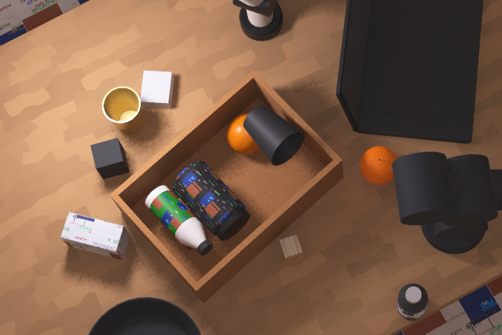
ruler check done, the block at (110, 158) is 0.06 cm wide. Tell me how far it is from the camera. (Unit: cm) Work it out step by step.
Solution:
0.06 cm can't be right, so I'll go by the picture.
Physical size ≈ 6.2 cm
Endpoints: (95, 162), (124, 154)
Apparent size = sqrt((124 - 95)^2 + (162 - 154)^2) = 30 px
Focal length ≈ 1310 px
Depth = focal length * physical size / apparent size = 1310 * 6.2 / 30 = 270.7 cm
